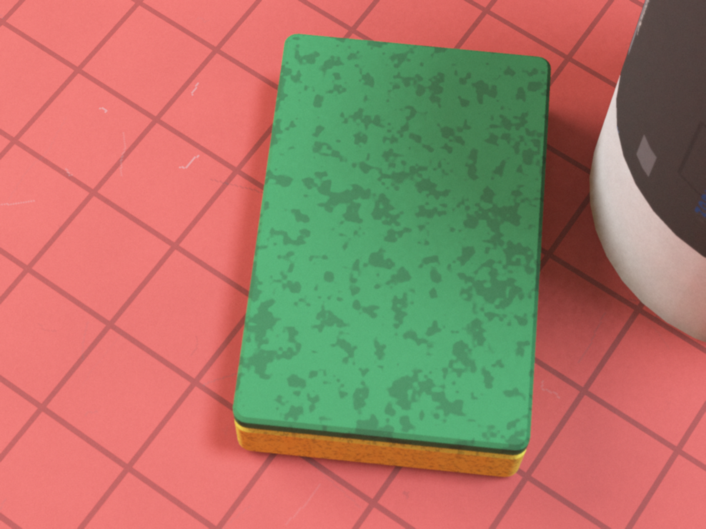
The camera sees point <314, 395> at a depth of 34 centimetres.
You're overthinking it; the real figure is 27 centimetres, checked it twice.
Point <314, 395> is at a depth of 27 centimetres.
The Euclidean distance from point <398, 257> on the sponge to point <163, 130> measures 6 centimetres.
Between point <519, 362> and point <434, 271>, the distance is 2 centimetres.
